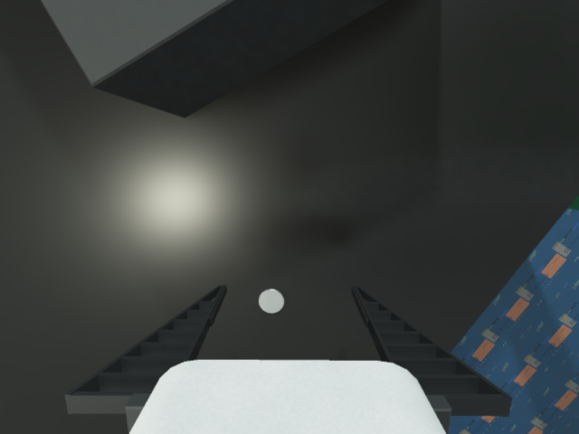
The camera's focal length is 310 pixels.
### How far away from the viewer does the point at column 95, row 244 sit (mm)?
223 millimetres

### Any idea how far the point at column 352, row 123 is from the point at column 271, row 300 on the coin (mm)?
133 millimetres

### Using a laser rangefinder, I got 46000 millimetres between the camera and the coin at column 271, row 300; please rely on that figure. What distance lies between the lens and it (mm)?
That 46000 millimetres doesn't fit this picture. I'd estimate 225 millimetres.

